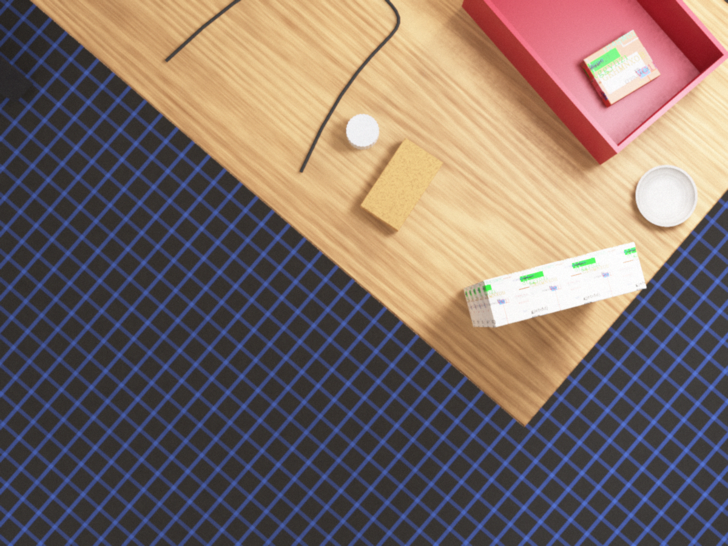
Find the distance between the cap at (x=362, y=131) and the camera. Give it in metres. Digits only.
1.7
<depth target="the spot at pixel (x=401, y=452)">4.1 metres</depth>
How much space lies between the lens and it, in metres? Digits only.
4.1
